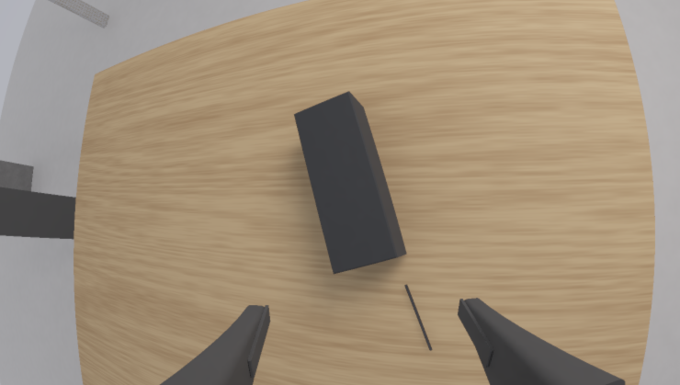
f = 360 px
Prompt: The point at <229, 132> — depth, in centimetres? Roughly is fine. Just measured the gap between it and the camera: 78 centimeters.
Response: 78

